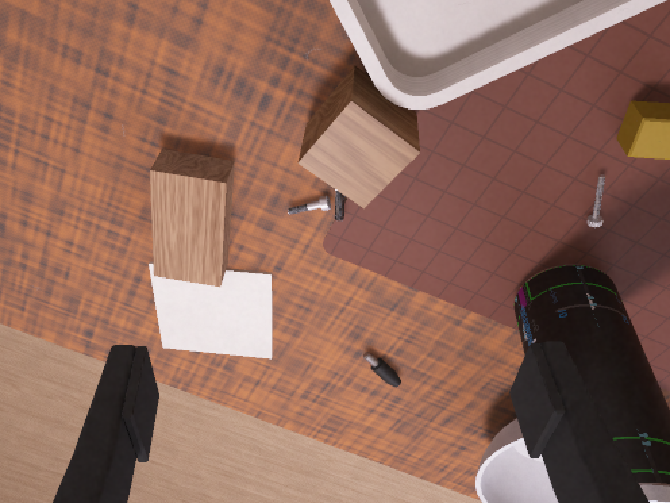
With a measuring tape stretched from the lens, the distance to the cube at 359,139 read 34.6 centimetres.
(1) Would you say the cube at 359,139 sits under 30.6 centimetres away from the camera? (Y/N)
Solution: N.
